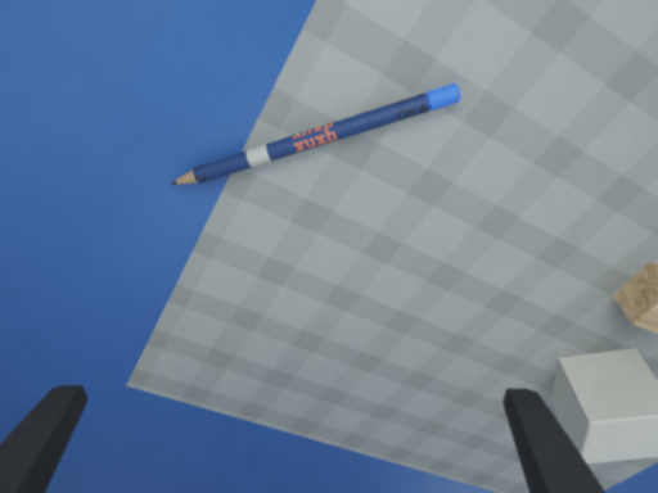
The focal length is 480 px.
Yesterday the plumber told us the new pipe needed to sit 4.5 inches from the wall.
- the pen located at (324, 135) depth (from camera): 7.6 inches
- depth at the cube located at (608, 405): 10.3 inches
